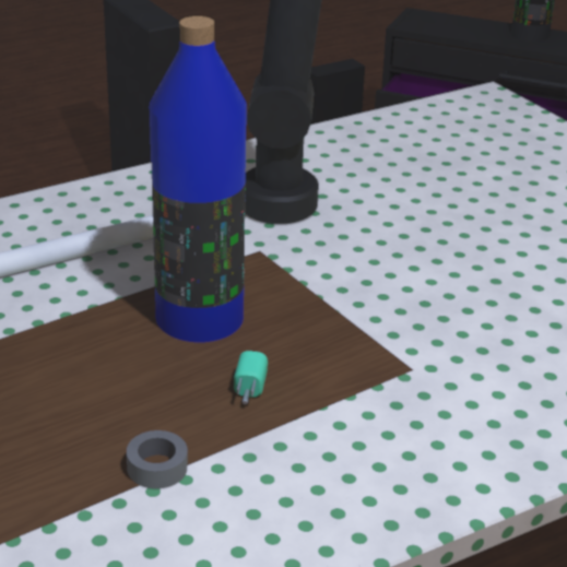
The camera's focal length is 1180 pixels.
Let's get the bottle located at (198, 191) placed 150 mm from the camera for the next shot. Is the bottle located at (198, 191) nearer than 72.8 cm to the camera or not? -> Nope
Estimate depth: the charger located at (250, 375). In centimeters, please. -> 106.6
